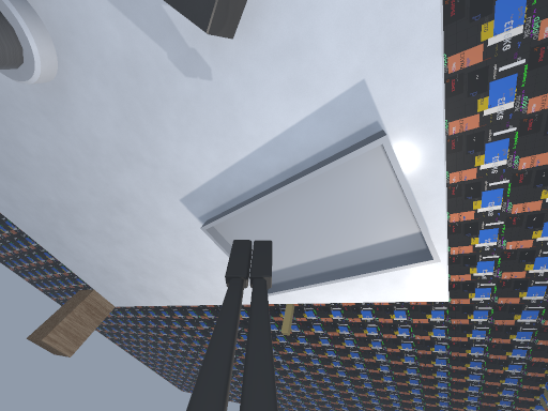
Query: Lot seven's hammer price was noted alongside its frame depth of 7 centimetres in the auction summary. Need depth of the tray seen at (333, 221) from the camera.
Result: Looks like 26.3 centimetres.
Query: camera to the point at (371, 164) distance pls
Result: Somewhere near 21.4 centimetres.
